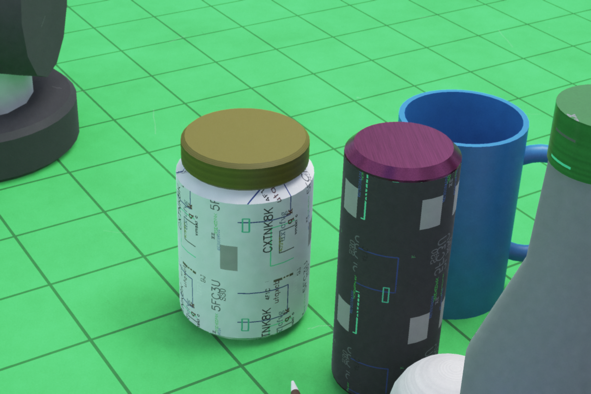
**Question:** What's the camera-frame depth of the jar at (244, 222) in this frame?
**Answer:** 0.528 meters

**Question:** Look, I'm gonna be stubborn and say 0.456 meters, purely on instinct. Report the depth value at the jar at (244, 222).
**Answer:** 0.528 meters

